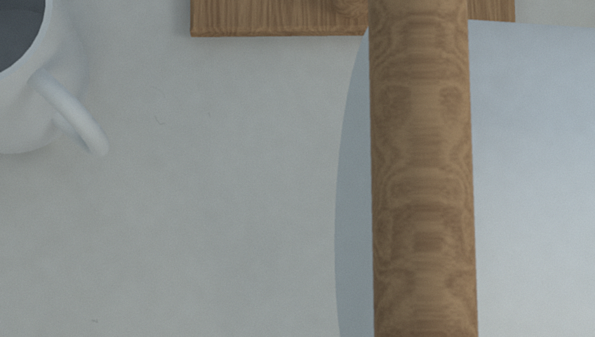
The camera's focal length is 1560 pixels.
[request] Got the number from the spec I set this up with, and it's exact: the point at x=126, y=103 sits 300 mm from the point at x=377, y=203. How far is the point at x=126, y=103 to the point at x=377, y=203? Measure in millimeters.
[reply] It comes to 300 mm.
